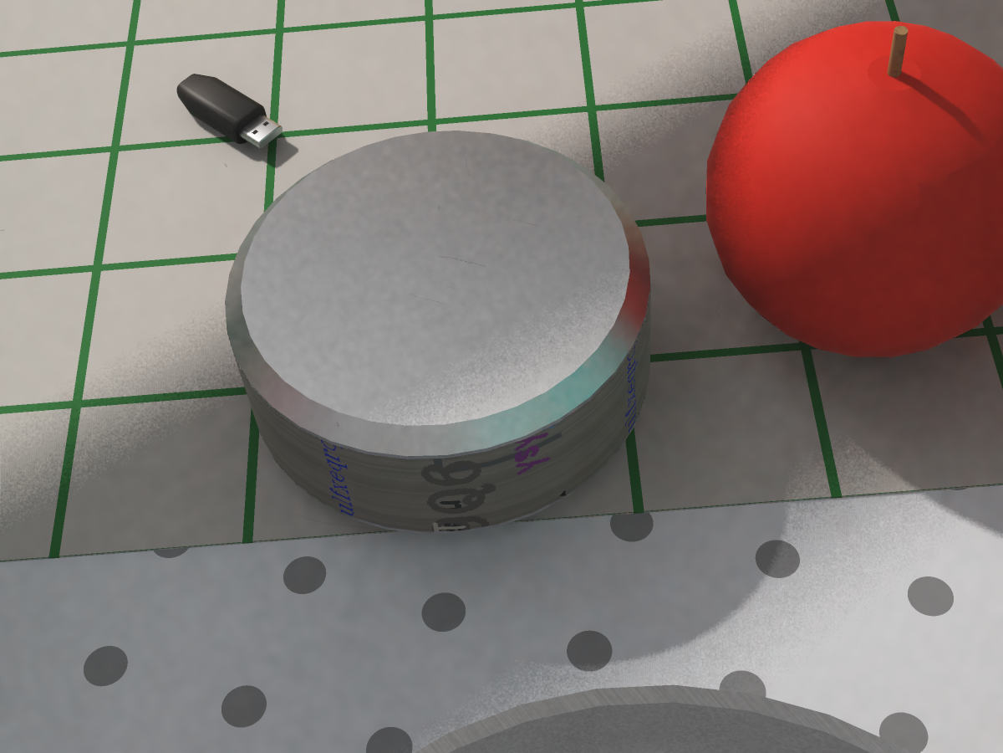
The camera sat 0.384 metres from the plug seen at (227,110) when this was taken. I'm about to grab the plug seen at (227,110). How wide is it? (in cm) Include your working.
Distance from the camera: about 38.4 cm (your figure)
Opposite edges: (216, 130), (239, 92)
Apparent size = sqrt((239 - 216)^2 + (130 - 92)^2) = 44 px
Focal length: about 1570 px
True size = distance from the camera * apparent size / focal length = 38.4 * 44 / 1570 = 1.1 cm
